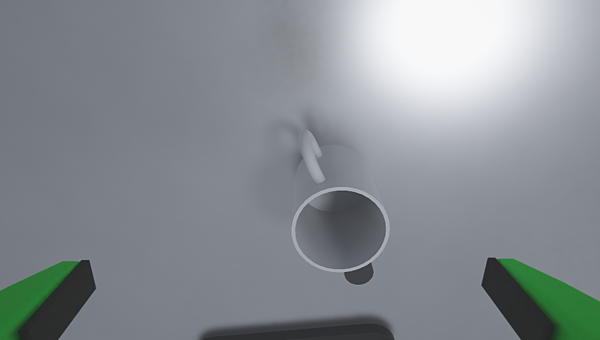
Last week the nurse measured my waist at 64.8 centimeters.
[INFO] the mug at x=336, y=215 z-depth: 39.7 centimeters
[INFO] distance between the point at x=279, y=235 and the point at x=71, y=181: 23.7 centimeters
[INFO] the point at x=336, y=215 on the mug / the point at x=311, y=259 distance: 9.6 centimeters
